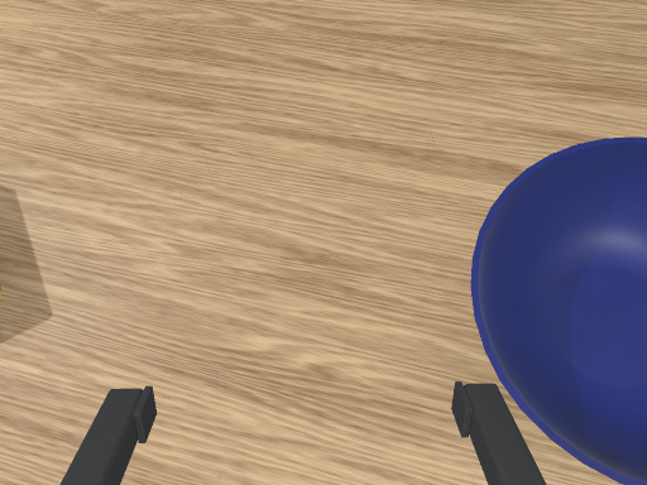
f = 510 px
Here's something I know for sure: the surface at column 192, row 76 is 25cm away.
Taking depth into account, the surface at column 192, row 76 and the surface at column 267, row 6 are 5.5cm apart.
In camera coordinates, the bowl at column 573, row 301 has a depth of 18.9cm.
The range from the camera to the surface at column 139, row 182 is 22.9cm.
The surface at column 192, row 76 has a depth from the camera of 25cm.
